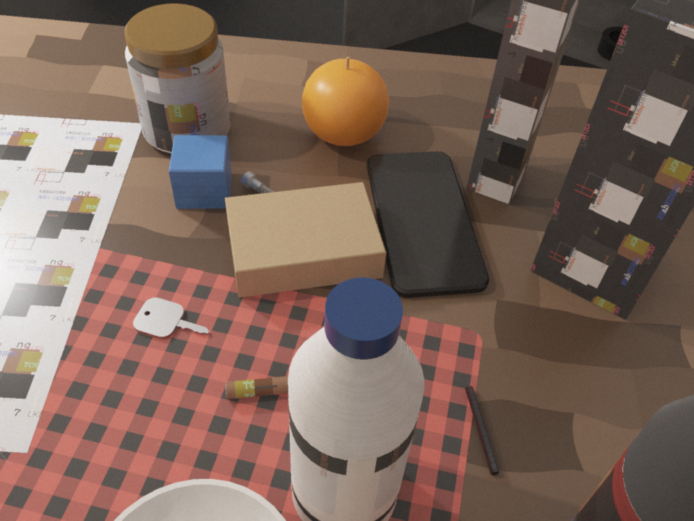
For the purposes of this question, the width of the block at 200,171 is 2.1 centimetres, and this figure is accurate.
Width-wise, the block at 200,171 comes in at 2.1 centimetres.
